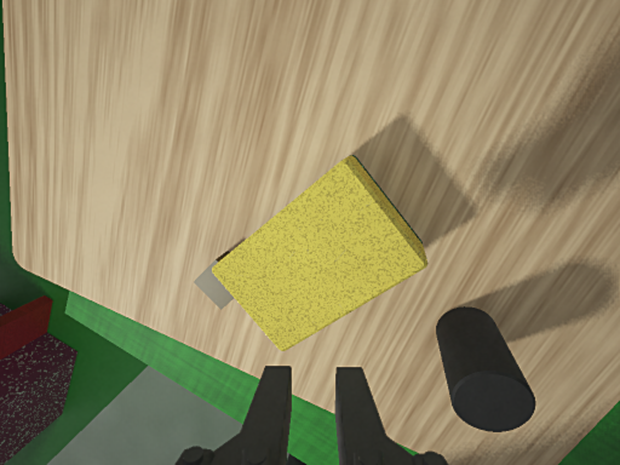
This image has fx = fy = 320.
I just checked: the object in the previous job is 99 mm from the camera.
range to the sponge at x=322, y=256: 169 mm
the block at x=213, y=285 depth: 212 mm
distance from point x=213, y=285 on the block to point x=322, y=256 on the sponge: 86 mm
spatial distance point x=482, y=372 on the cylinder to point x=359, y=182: 103 mm
